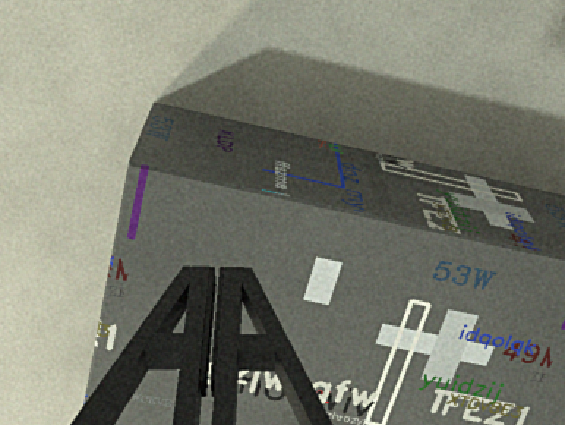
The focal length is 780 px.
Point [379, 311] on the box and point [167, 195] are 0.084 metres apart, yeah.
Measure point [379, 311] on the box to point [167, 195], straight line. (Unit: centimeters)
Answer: 8.4 cm
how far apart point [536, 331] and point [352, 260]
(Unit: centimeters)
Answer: 7.2 cm
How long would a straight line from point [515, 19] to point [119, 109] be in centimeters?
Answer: 15.4 cm
